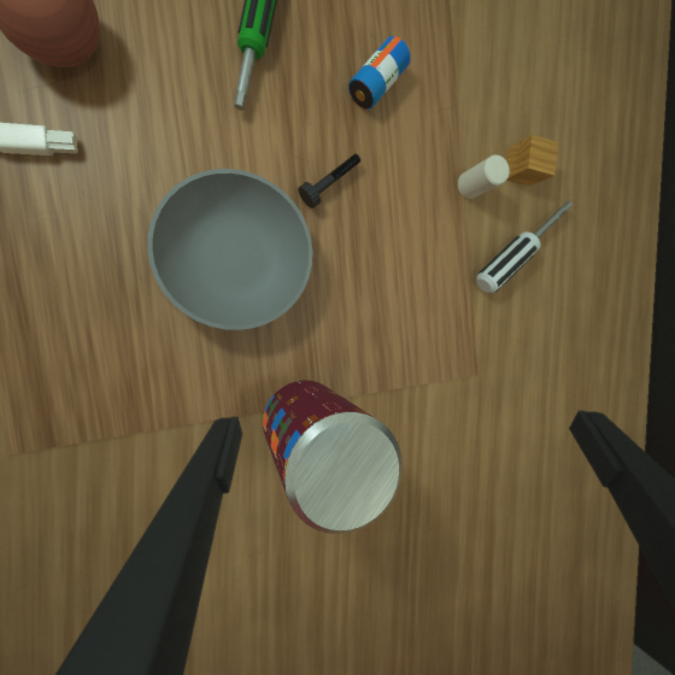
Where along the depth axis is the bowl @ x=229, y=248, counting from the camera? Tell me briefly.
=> It's roughly 11.6 in from the lens.
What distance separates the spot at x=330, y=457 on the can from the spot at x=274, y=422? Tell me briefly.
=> My estimate is 2.8 in.
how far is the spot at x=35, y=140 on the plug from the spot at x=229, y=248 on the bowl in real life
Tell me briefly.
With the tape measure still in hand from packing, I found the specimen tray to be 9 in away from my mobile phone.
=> Approximately 5.3 in.
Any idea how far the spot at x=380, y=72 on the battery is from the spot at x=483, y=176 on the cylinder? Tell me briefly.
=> 4.5 in
